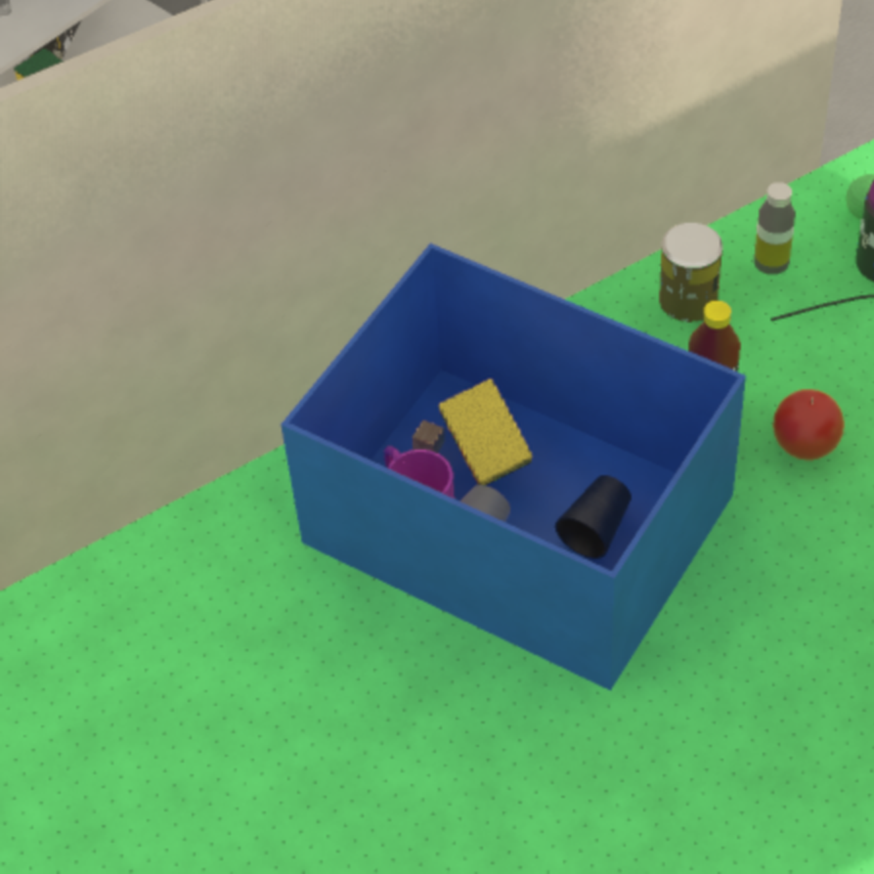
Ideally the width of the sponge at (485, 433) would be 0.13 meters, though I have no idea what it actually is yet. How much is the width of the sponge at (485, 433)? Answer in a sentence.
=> The sponge at (485, 433) has a width of 0.07 meters.
